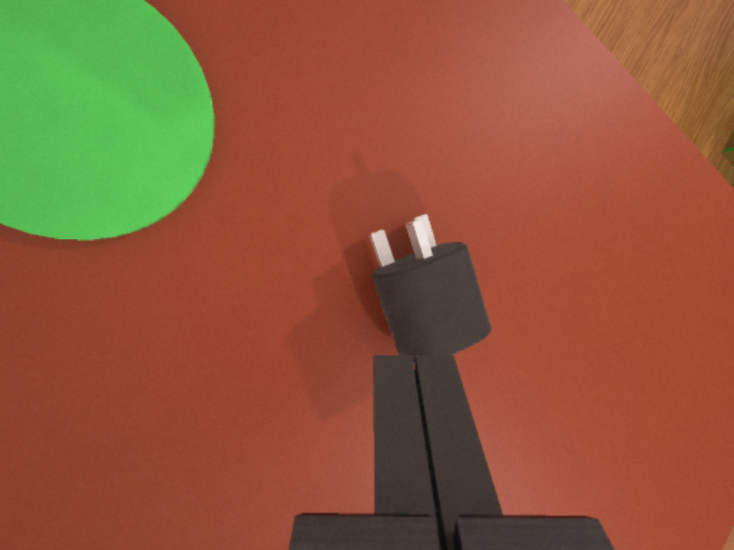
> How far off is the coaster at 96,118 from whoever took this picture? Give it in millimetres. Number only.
134
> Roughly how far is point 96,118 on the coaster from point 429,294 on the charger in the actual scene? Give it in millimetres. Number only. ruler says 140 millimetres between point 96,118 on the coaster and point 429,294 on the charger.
140
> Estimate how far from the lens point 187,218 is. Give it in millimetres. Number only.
149
